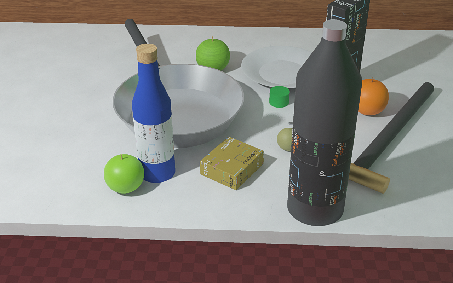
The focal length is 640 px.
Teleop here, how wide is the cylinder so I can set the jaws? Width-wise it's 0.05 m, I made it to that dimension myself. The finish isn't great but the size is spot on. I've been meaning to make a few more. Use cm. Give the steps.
Real span = 5.0 cm (your figure)
There's nothing to calculate: the width is 5.0 cm.
